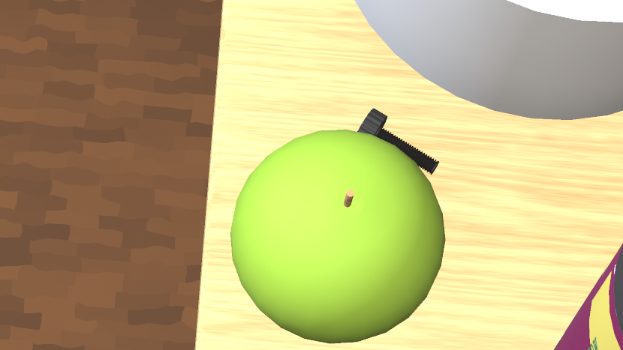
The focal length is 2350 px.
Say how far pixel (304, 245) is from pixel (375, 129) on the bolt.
0.085 m.
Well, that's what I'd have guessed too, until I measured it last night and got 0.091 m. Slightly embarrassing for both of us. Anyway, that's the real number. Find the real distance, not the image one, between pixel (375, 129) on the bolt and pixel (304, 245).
0.091 m.
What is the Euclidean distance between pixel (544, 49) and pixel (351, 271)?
0.113 m.
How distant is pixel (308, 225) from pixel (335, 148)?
0.033 m.
